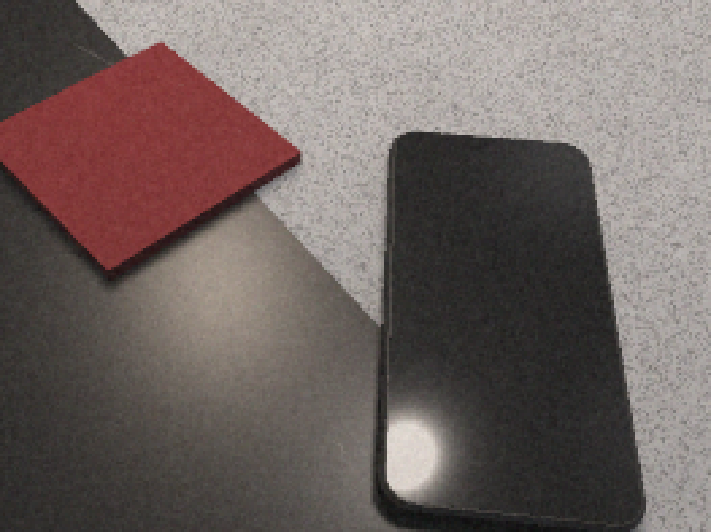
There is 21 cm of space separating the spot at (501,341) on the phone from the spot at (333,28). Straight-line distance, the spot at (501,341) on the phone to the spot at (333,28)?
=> 21 cm
